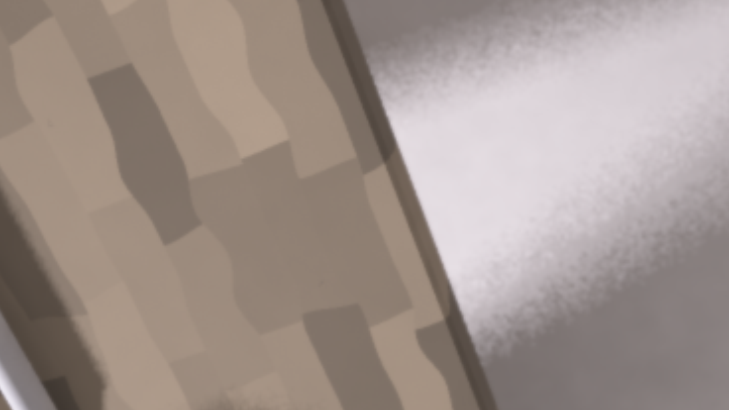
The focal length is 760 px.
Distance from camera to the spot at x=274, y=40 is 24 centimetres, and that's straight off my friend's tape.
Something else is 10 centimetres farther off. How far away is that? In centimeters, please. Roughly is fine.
34 centimetres.
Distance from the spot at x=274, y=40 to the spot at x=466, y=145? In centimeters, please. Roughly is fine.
73 centimetres.
